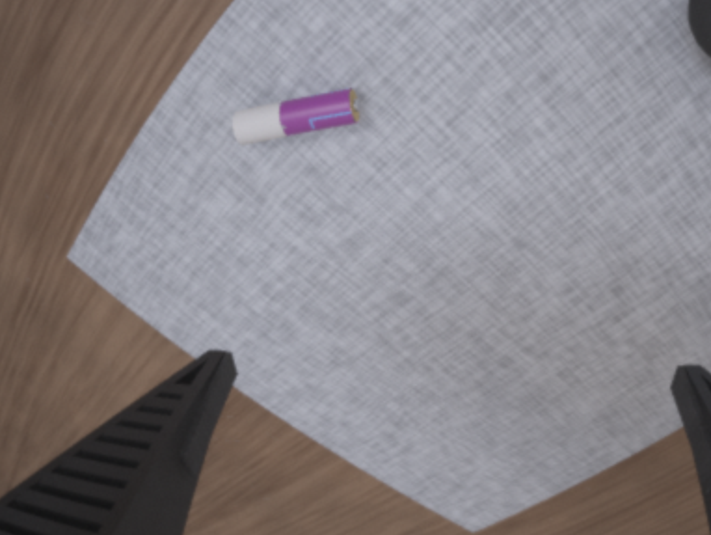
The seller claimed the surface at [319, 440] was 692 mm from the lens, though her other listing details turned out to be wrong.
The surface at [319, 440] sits 348 mm from the camera.
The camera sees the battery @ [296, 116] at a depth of 218 mm.
